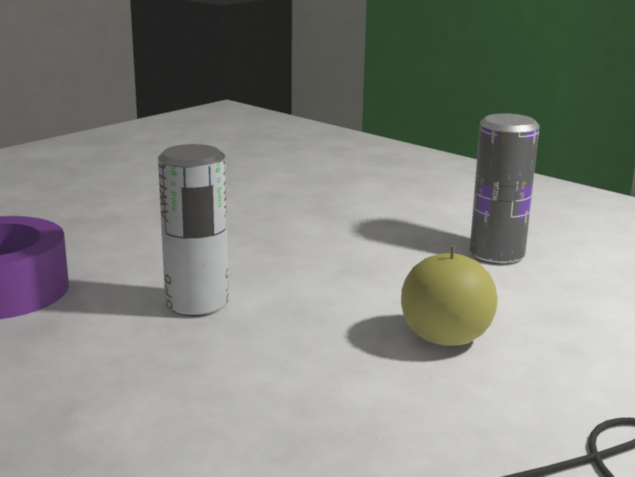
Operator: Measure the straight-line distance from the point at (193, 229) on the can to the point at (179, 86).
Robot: 282.6 centimetres
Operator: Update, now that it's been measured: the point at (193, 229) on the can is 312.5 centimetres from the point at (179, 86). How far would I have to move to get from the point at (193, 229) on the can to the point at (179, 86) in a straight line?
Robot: Using the given value, 312.5 centimetres.
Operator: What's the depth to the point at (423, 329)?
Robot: 76.2 centimetres from the camera.
